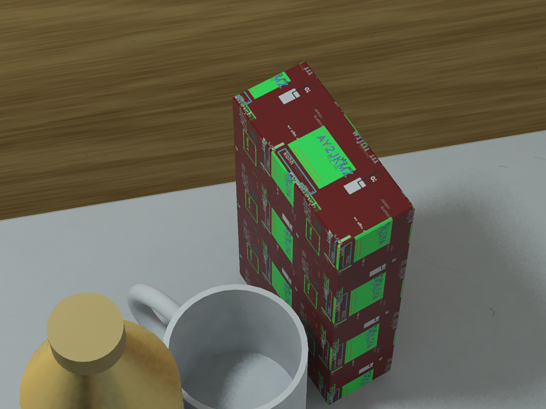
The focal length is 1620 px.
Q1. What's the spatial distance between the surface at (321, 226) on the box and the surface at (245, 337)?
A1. Just about 154mm.

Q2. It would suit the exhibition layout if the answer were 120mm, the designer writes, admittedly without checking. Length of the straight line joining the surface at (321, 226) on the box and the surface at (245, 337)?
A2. It comes to 154mm.

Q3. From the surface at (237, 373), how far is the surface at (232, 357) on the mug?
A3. Approximately 10mm.

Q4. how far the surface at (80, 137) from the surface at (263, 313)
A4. I'd say 384mm.

